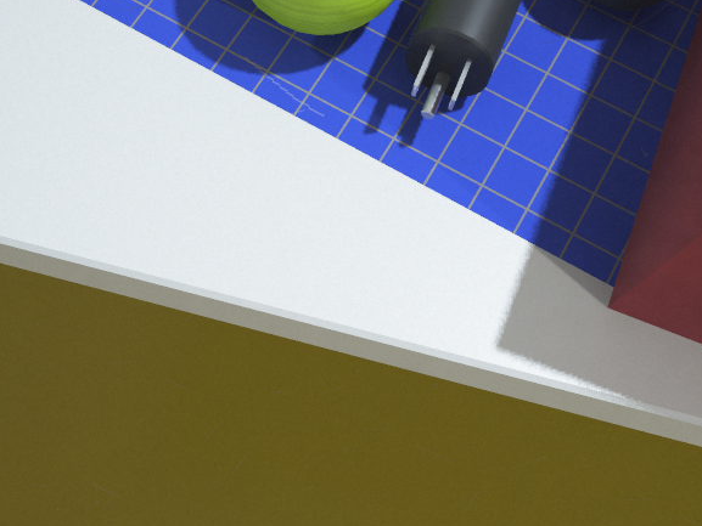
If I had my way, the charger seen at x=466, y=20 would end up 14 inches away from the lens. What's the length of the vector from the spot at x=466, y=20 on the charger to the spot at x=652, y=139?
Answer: Approx. 3.2 inches.
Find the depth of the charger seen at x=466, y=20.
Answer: Approx. 10.5 inches.
